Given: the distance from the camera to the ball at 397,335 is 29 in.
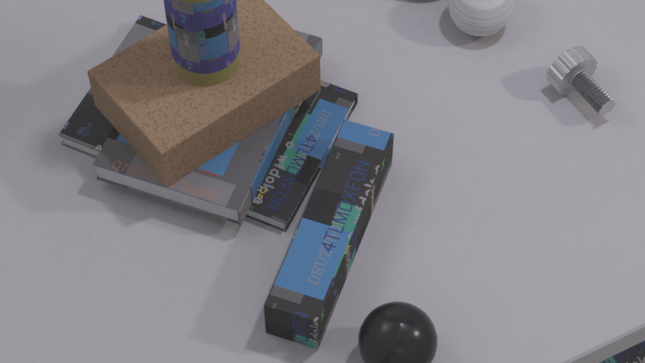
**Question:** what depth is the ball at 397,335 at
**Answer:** 29 in.

